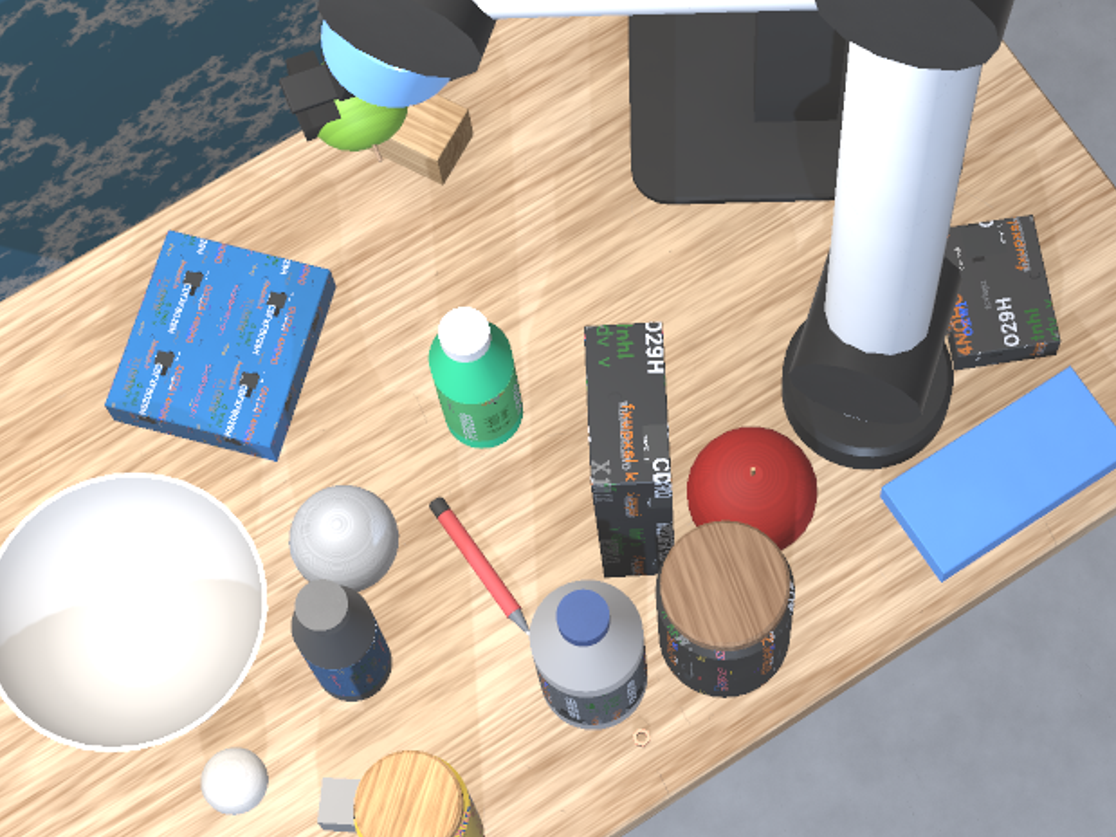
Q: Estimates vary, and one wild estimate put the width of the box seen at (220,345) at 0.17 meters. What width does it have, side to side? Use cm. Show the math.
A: Distance from the camera ≈ 165.1 cm
Opposite edges: (137, 317), (305, 373)
Size in the image = √((305 - 137)² + (373 - 317)²) = 177 px
Focal length ≈ 2620 px
Real size = distance from the camera × size in the image / focal length = 165.1 × 177 / 2620 = 11.2 cm
